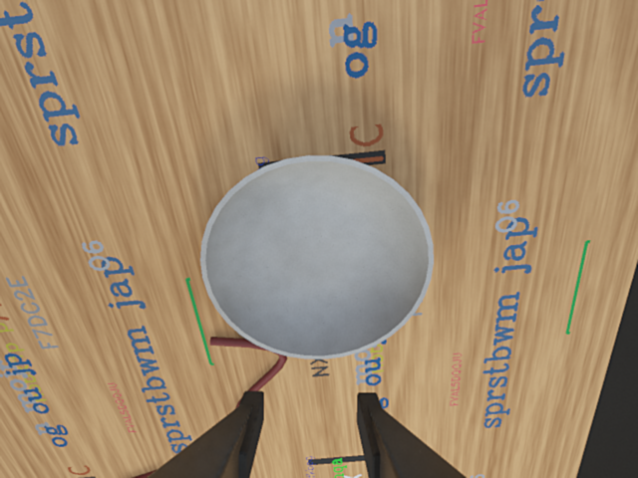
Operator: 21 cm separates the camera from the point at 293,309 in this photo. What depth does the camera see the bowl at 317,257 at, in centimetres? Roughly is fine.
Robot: It's 20 cm away.
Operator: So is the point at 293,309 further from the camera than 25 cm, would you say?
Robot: no
